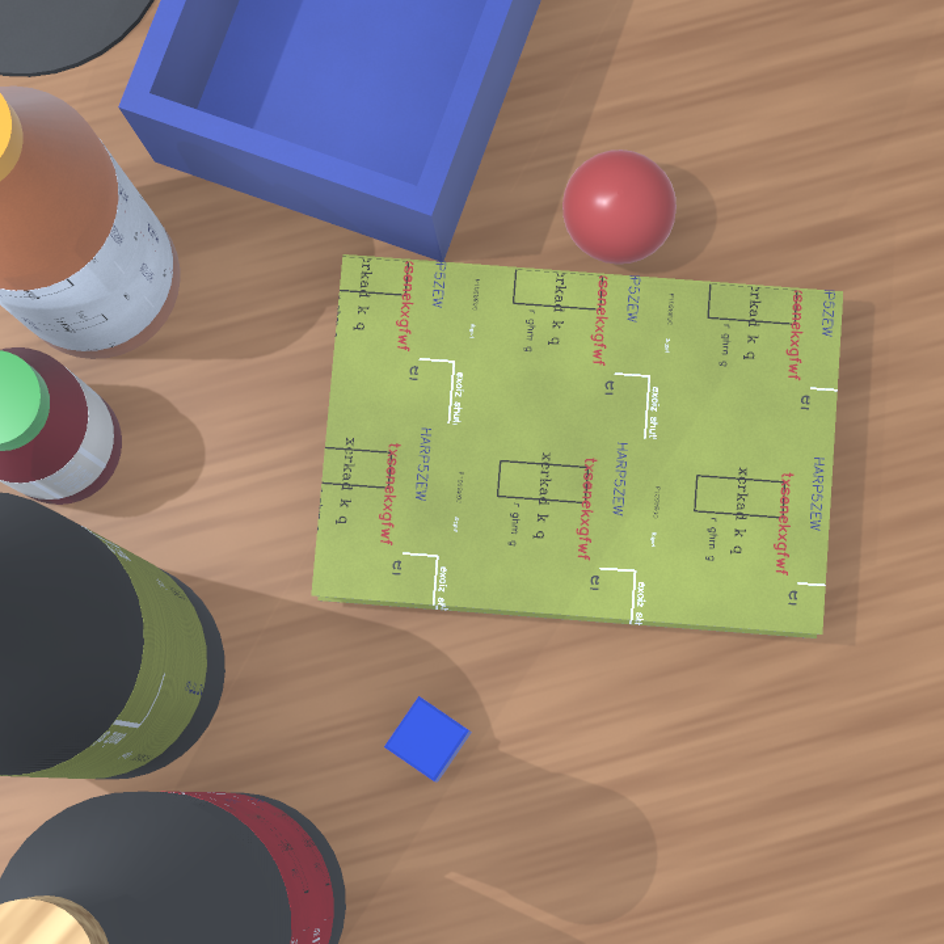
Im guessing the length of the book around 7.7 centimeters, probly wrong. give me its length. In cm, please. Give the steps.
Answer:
Depth ≈ 78.4 cm
Endpoints: (326, 426), (831, 465)
Span in pixels = sqrt((831 - 326)^2 + (465 - 426)^2) = 507 px
Focal length ≈ 2280 px
True span = depth * span in pixels / focal length = 78.4 * 507 / 2280 = 17.4 cm
